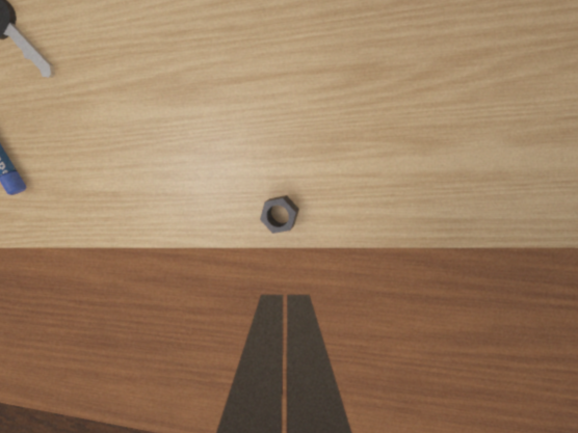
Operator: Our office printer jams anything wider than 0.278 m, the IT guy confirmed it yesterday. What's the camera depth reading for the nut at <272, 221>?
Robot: 0.188 m.
